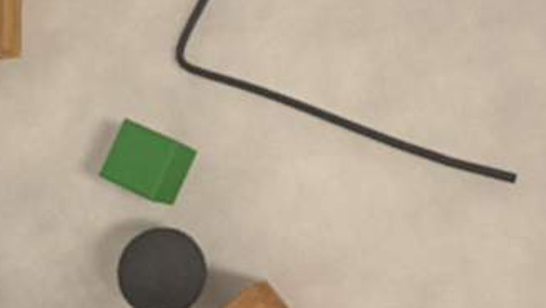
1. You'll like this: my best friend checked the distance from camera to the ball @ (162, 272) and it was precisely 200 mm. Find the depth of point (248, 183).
The camera is 235 mm from point (248, 183).
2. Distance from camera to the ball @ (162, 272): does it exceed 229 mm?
nope
